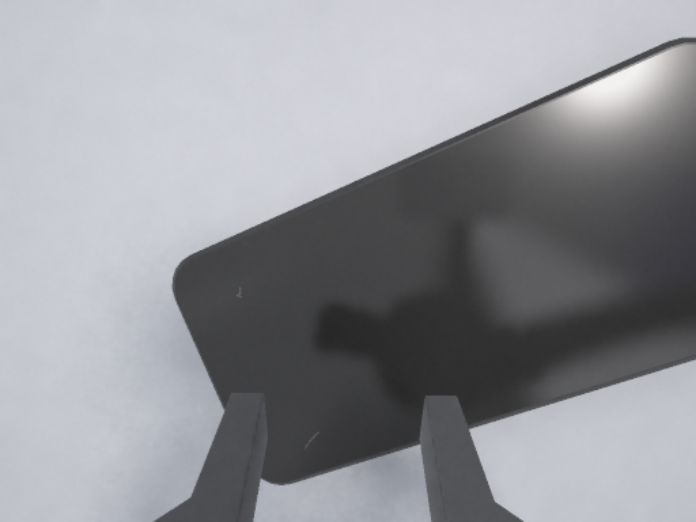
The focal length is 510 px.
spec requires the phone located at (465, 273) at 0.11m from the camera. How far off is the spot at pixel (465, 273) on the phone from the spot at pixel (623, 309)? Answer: 0.037m
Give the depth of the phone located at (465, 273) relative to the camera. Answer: 0.128m
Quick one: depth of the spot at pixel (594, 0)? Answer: 0.122m
